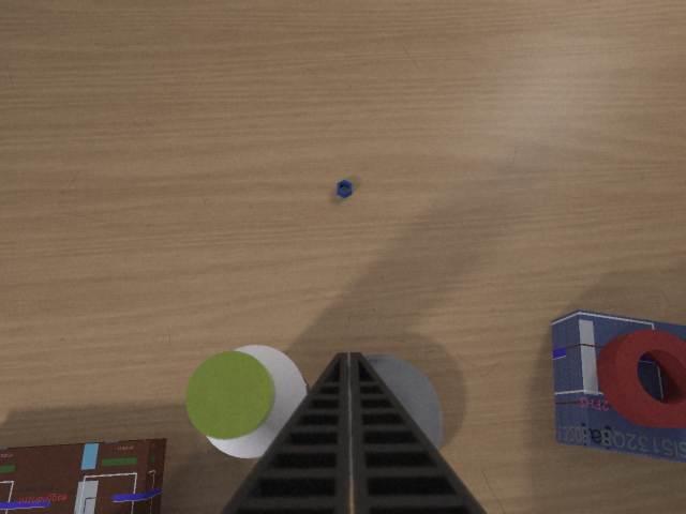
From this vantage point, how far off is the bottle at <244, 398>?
14.3 centimetres
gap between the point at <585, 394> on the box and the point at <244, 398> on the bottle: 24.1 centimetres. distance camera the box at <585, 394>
27.7 centimetres
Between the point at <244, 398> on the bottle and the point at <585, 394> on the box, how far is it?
24.1 centimetres
